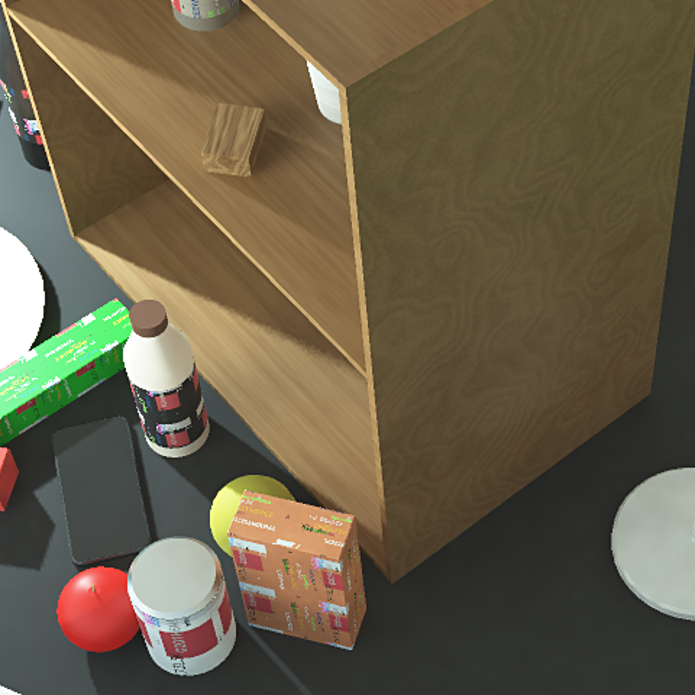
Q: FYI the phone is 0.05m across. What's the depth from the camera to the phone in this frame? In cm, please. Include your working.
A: Physical size = 5.0 cm, as given
Opposite edges: (61, 499), (139, 484)
Size in pixels = √((139 - 61)² + (499 - 484)²) = 79 px
Focal length ≈ 1820 px
Distance = focal length × physical size / size in pixels = 1820 × 5.0 / 79 = 115.2 cm
